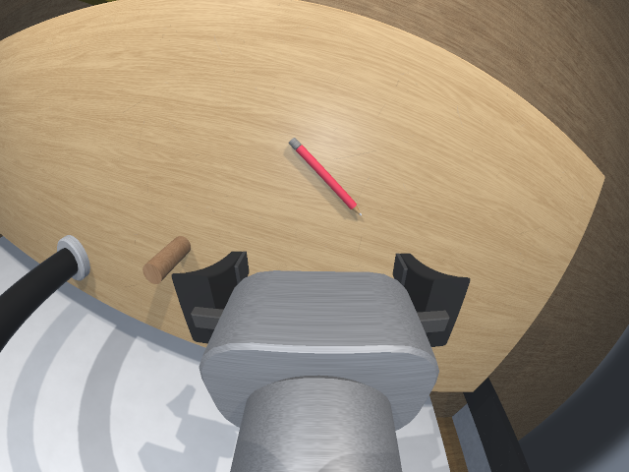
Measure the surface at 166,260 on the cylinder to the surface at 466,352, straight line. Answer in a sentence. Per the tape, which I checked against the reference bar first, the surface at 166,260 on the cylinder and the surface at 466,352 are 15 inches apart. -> The Euclidean distance from the surface at 166,260 on the cylinder to the surface at 466,352 measures 15 inches.
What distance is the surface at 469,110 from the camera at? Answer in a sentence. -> In camera coordinates, the surface at 469,110 has a depth of 7.3 inches.
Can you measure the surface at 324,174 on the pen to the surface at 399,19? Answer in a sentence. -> Between the surface at 324,174 on the pen and the surface at 399,19, the distance is 29.7 inches.
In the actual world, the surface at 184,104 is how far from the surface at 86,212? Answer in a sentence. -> As the crow flies, the surface at 184,104 to the surface at 86,212 is 7.6 inches.
